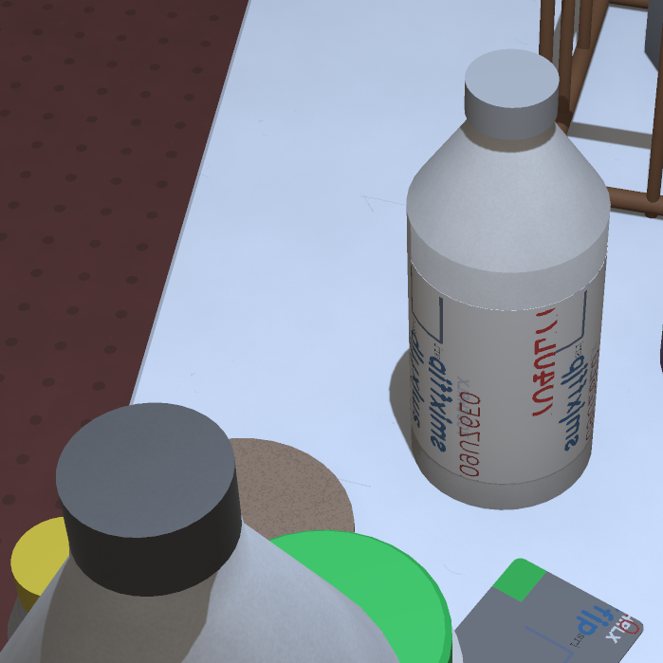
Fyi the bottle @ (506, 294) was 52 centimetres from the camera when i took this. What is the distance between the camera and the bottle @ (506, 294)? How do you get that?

Distance = 52.0 cm (given)
There's nothing to calculate: the depth is 52.0 cm.
